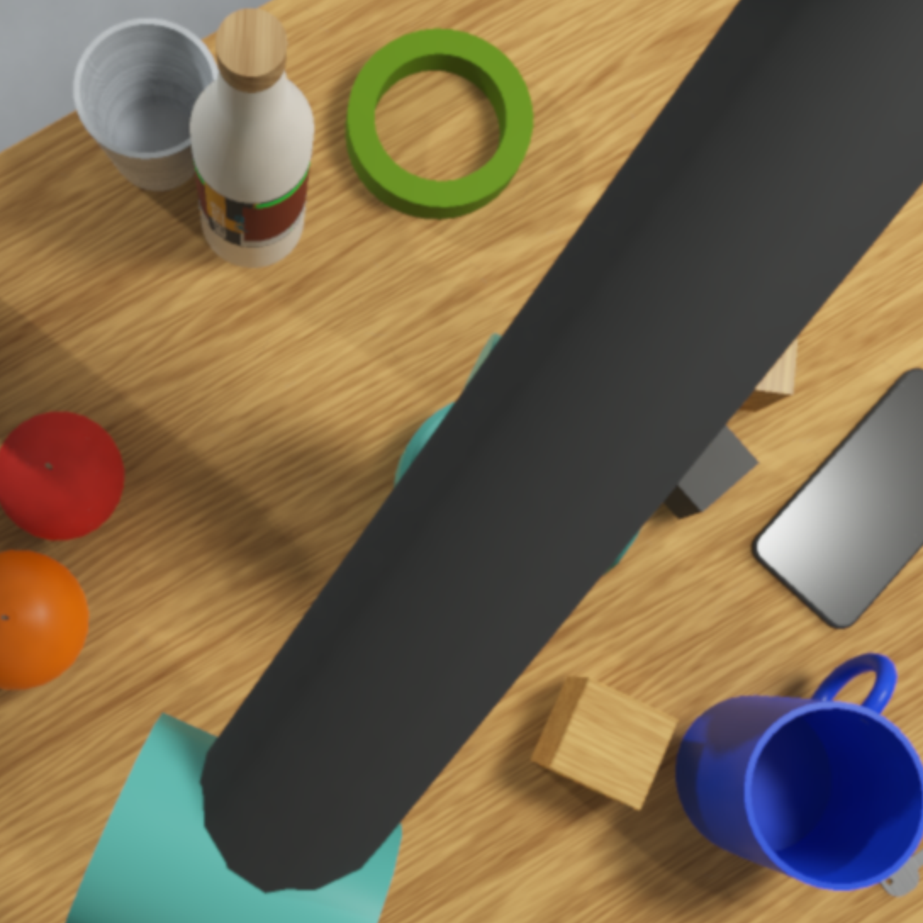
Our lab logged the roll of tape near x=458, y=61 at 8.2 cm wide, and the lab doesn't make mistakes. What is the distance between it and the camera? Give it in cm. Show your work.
True span ≈ 8.2 cm (given)
Edge pixels: (346, 124), (531, 124)
Apparent span = 531 − 346 = 185 px
Focal length ≈ 1370 px
Depth = focal length × true span / apparent span = 1370 × 8.2 / 185 = 60.7 cm
